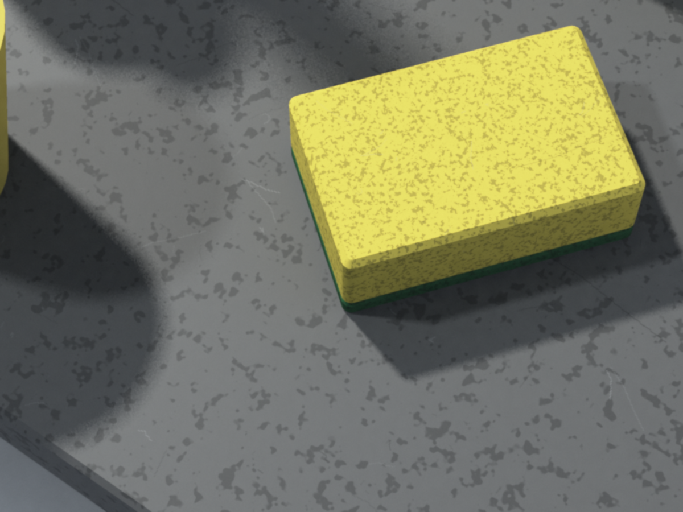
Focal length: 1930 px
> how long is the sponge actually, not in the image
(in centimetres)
Approximately 10.1 centimetres
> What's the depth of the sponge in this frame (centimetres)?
Approximately 59.1 centimetres
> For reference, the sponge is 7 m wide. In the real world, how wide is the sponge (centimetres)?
Roughly 7 centimetres. The 7 m figure must have the wrong number or unit.
